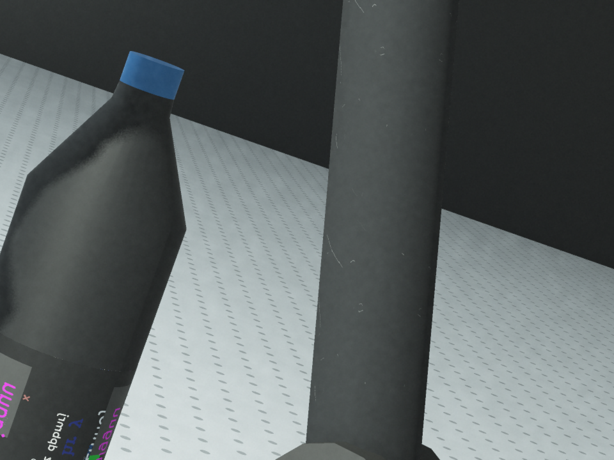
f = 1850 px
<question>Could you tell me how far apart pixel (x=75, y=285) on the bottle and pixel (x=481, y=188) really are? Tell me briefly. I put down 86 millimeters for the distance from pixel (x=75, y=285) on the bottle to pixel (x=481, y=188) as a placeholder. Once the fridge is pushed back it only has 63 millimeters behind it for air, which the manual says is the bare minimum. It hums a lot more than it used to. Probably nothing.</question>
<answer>Taking depth into account, pixel (x=75, y=285) on the bottle and pixel (x=481, y=188) are 3555 millimeters apart.</answer>
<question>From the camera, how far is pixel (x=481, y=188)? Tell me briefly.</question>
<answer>The camera sees pixel (x=481, y=188) at a depth of 4442 millimeters.</answer>
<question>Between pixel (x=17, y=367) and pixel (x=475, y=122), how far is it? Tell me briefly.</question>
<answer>The direct distance between pixel (x=475, y=122) and pixel (x=17, y=367) works out to 3535 millimeters.</answer>
